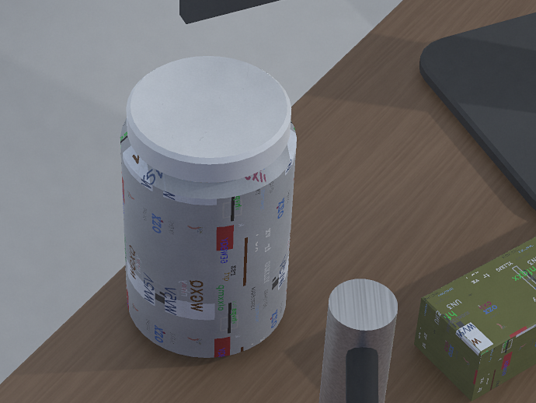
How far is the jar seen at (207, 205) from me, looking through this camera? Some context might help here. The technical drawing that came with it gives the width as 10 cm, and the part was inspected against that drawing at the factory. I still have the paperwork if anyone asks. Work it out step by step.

Actual size ≈ 10.0 cm (from the question)
Endpoints: (123, 206), (291, 206)
Size in pixels = 291 - 123 = 168 px
Focal length ≈ 1490 px
Distance = focal length * actual size / size in pixels = 1490 * 10.0 / 168 = 88.7 cm
